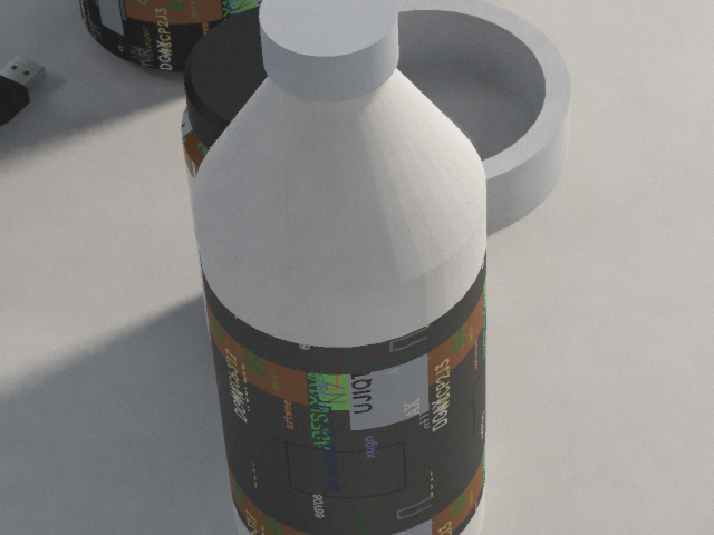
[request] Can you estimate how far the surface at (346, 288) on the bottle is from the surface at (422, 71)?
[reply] ~24.7 centimeters
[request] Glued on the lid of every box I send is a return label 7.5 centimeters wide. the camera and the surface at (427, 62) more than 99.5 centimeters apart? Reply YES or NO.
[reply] NO
